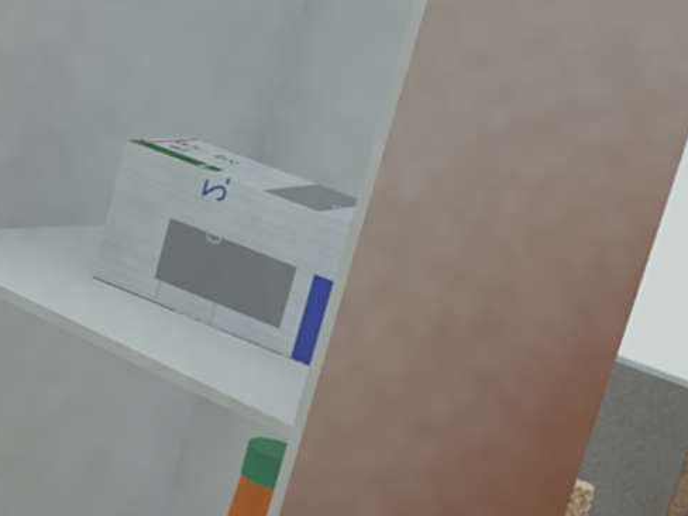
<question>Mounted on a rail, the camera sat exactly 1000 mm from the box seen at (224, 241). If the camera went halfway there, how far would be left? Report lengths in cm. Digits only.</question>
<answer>50</answer>
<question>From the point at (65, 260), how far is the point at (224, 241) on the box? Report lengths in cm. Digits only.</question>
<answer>9.9</answer>
